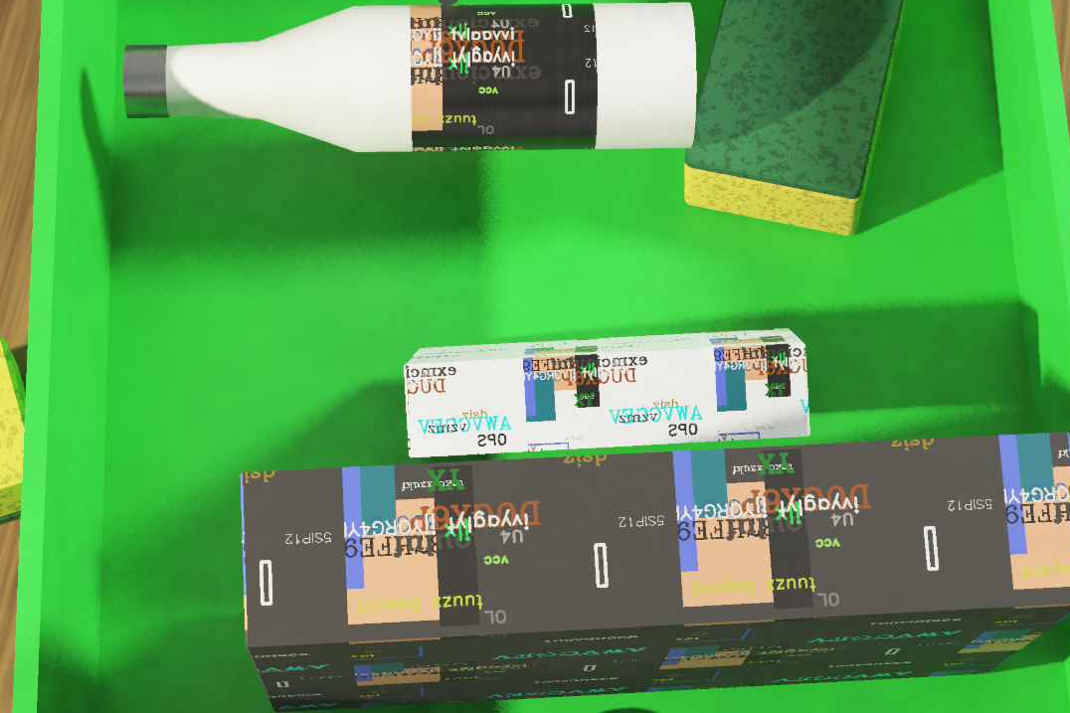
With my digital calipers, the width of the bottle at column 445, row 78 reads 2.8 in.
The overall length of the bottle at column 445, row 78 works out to 11 in.
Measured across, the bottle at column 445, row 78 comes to 2.8 in.
